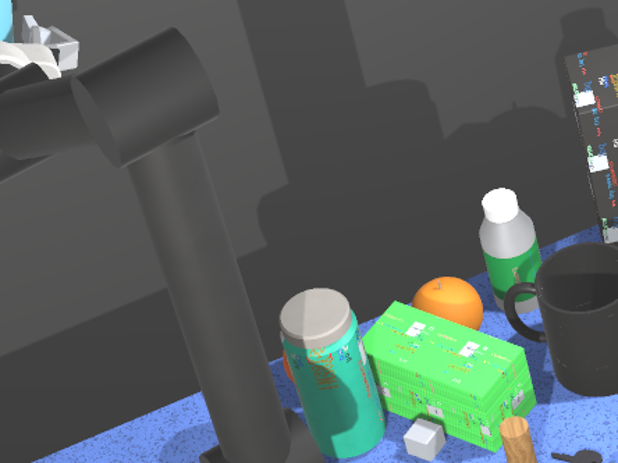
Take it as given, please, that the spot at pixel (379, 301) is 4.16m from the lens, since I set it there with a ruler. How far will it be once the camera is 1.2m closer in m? 2.96
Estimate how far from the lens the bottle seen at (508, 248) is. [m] 3.48
